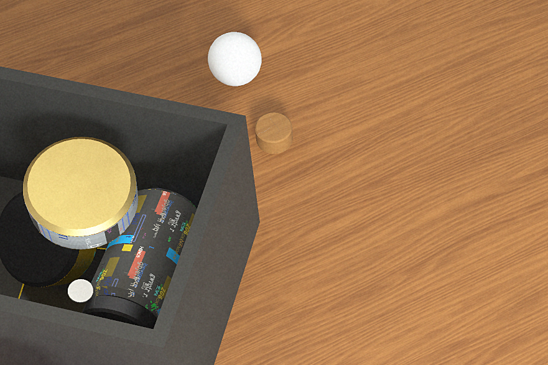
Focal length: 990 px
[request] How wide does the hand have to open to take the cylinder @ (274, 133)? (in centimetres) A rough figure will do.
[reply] 3 cm.
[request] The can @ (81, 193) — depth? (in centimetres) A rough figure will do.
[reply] 75 cm.
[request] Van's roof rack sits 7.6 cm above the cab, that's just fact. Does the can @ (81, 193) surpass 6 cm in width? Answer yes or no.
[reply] Yes.
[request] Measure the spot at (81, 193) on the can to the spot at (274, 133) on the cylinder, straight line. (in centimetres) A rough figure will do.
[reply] 24 cm.
